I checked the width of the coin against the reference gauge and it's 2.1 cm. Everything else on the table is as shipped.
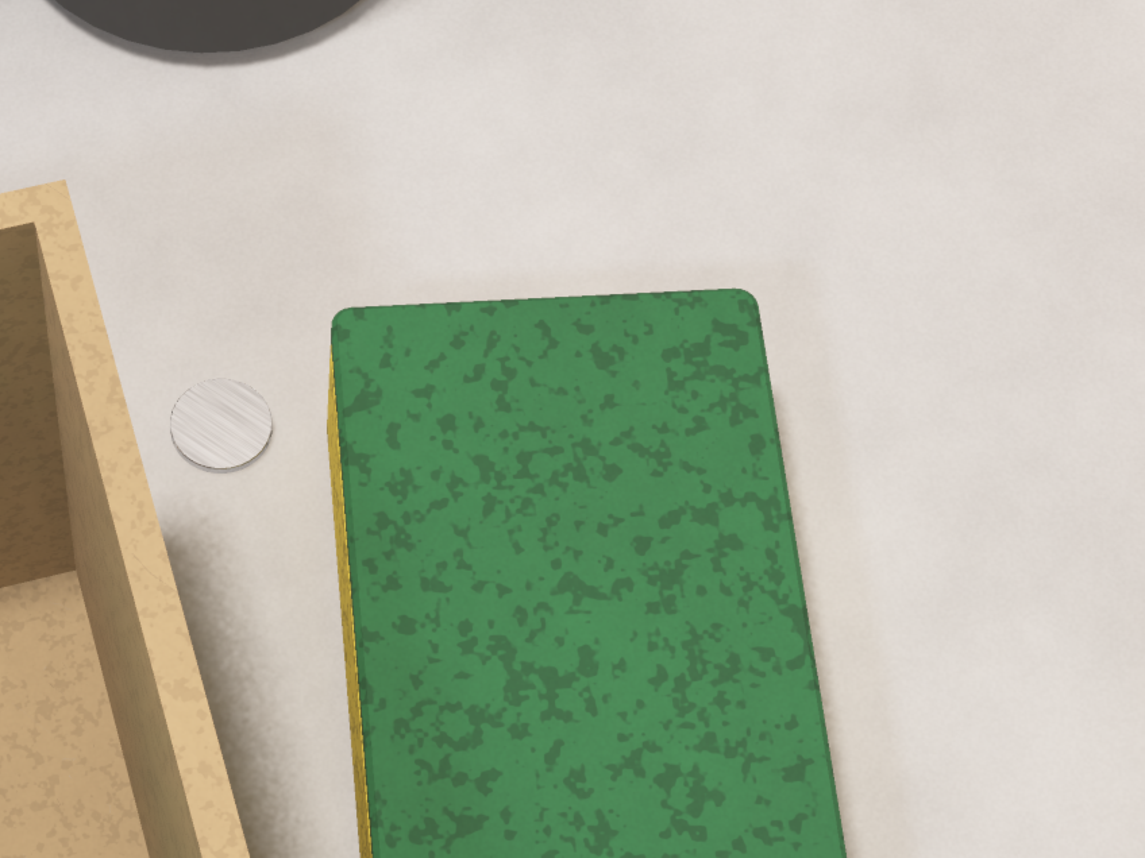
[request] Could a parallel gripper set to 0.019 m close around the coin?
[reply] Nope.
